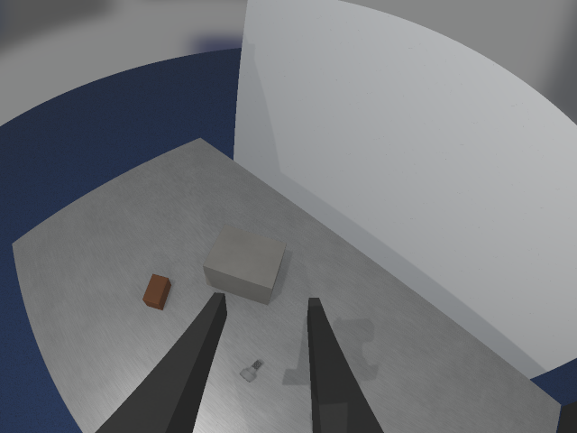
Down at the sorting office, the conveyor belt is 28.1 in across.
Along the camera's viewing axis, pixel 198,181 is 24.8 in out.
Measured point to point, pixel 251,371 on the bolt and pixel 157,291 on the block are 8.1 in apart.
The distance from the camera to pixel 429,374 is 15 in.
